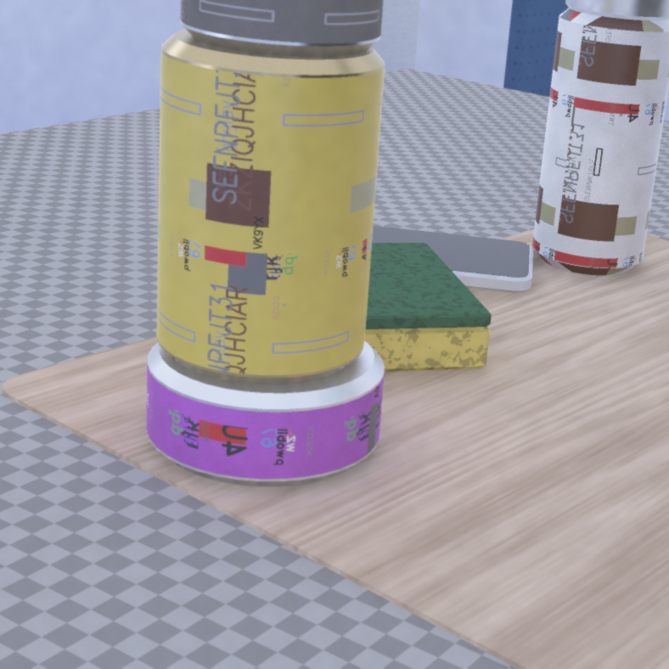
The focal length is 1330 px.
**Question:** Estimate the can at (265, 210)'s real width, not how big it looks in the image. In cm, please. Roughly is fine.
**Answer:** The physical width of the can at (265, 210) comes out to 7 cm.

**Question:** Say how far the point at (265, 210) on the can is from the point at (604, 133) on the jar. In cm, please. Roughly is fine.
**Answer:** As the crow flies, the point at (265, 210) on the can to the point at (604, 133) on the jar is 30 cm.

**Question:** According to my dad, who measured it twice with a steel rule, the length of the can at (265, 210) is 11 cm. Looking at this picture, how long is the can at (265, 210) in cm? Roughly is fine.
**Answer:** The longest visible dimension of the can at (265, 210) is 11 cm.

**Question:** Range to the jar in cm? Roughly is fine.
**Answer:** The distance from the camera to the jar is 69 cm.

